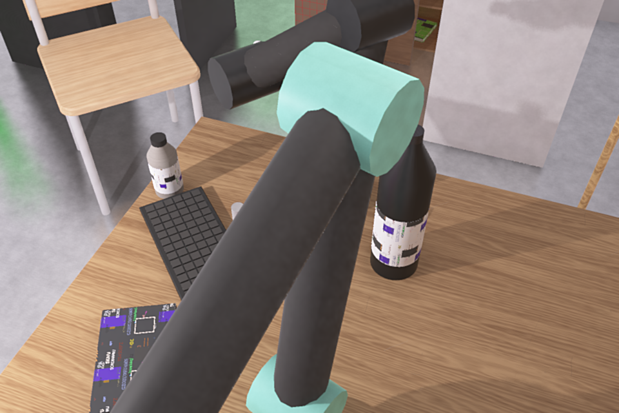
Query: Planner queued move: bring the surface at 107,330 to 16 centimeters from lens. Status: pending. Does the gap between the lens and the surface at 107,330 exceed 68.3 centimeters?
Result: Yep.
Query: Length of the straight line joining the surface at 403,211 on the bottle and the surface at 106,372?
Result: 52.3 centimeters.
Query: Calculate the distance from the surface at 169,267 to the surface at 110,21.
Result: 173.2 centimeters.
